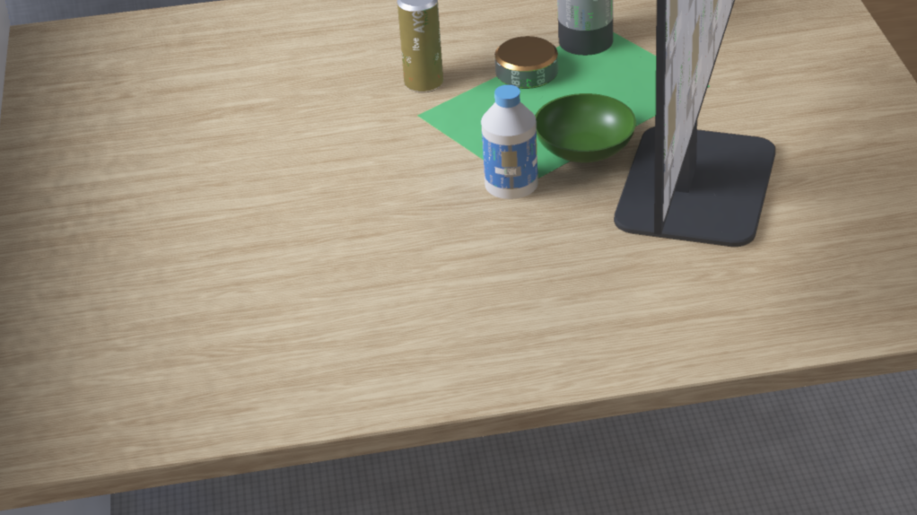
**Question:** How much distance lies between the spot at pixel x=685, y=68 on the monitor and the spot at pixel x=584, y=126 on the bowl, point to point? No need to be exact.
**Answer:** Somewhere around 37 cm.

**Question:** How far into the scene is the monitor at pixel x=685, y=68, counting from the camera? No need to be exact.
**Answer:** I'd estimate 194 cm.

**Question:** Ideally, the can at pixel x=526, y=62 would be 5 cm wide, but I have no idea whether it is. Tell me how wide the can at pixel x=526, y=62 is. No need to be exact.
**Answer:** I'd estimate 8 cm.

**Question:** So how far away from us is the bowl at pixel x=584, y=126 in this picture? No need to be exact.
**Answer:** Maybe 230 cm.

